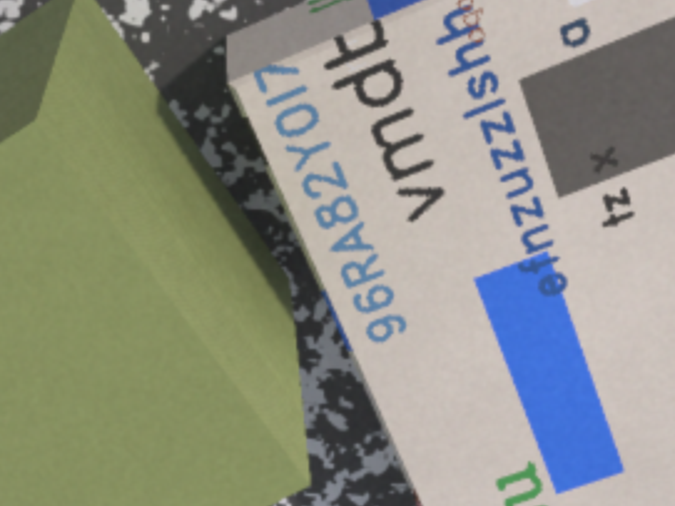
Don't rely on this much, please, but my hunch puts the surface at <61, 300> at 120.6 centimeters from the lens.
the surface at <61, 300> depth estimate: 15.7 centimeters
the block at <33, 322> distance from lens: 15.8 centimeters
